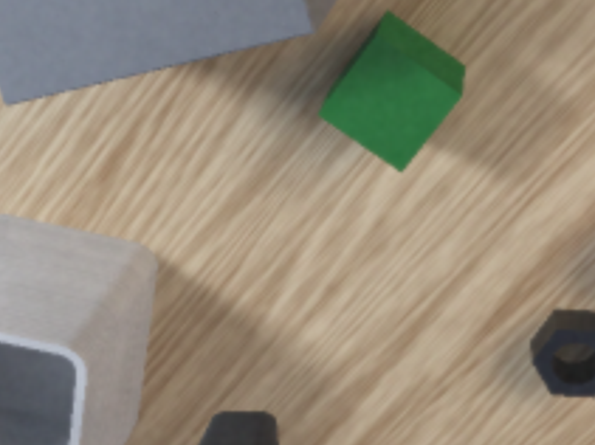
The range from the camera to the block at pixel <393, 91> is 36 centimeters.
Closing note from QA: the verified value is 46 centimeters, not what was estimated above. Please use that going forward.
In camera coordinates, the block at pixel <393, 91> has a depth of 46 centimeters.
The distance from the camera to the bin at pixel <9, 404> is 63 centimeters.
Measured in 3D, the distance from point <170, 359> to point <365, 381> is 11 centimeters.
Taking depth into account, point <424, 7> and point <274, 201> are 13 centimeters apart.
